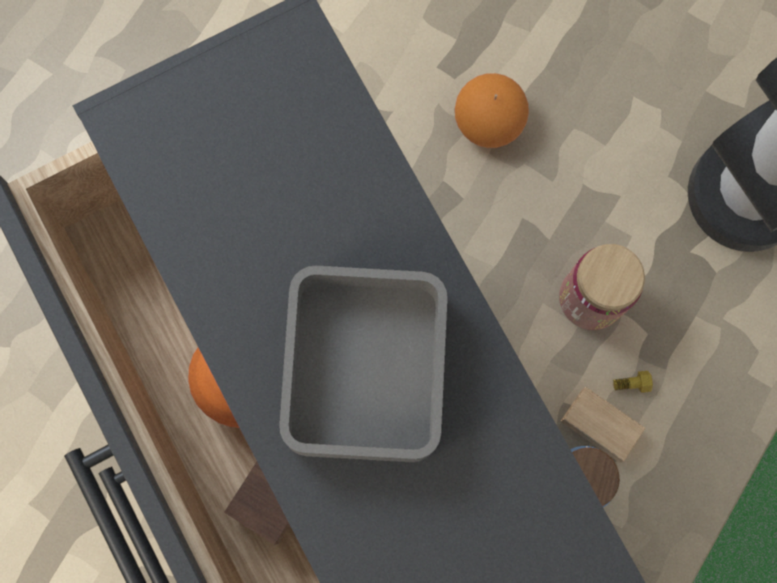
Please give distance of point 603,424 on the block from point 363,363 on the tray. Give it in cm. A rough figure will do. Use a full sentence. The distance from point 603,424 on the block to point 363,363 on the tray is 57 cm.
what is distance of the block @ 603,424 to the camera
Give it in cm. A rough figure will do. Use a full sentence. The scene depth at the block @ 603,424 is 121 cm.
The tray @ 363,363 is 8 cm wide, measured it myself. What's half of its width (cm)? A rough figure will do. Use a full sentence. That comes to 4 cm.
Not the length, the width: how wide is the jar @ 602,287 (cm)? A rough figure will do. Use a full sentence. Width-wise, the jar @ 602,287 comes in at 6 cm.
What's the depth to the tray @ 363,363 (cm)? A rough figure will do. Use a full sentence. Relative to the camera, the tray @ 363,363 sits at a depth of 65 cm.
